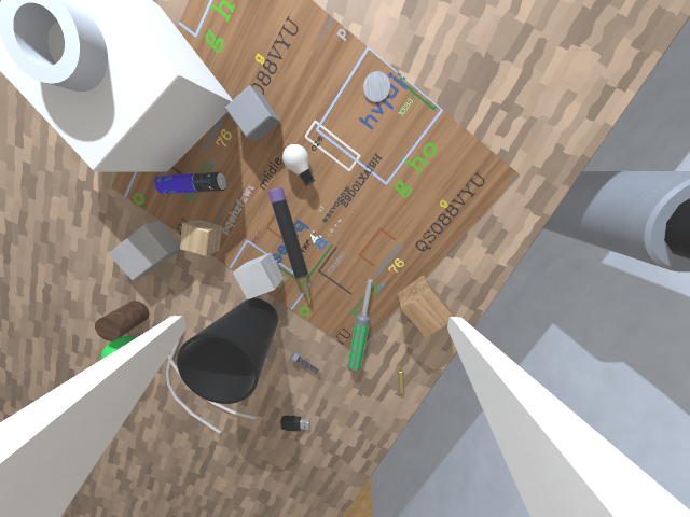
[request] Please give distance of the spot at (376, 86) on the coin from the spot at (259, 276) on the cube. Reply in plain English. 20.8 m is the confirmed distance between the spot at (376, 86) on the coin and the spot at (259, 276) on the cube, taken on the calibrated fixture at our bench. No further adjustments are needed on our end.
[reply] About 20.8 centimeters, going by the photo. Is 20.8 m a typo?
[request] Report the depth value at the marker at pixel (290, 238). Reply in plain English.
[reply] Looks like 28.3 centimeters.
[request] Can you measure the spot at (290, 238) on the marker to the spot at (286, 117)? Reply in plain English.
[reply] My estimate is 11.5 centimeters.
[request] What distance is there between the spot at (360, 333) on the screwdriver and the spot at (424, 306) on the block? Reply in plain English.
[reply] About 8.1 centimeters, straight-line.
